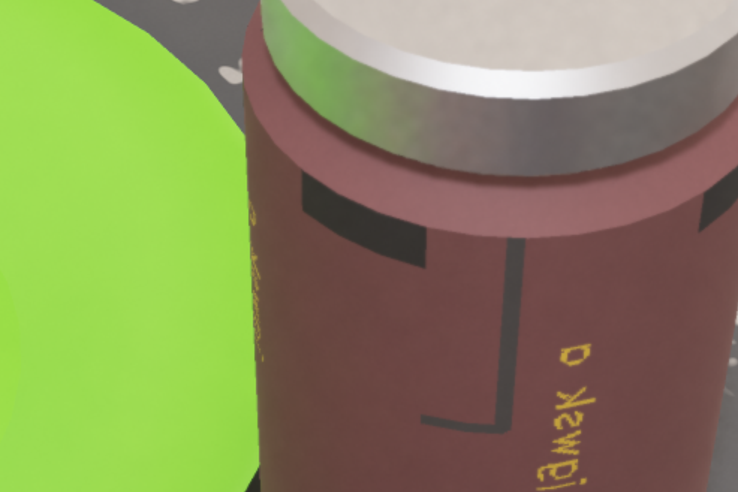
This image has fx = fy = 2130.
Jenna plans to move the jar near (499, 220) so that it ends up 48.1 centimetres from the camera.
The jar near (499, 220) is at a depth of 23.6 centimetres.
